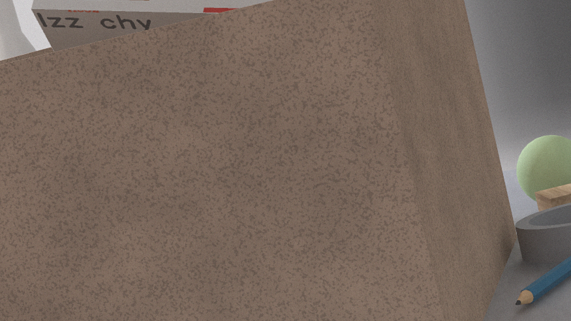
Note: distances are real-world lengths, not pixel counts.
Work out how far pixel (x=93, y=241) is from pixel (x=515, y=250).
about 41cm

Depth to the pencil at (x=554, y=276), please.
about 112.4cm

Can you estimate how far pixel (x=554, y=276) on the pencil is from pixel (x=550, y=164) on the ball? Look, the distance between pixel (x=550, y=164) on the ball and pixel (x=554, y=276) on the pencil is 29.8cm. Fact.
29.8cm

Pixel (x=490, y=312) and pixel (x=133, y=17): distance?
about 28.7cm

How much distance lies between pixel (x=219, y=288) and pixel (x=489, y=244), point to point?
about 27cm

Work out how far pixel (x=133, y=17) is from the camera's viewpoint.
about 102.6cm

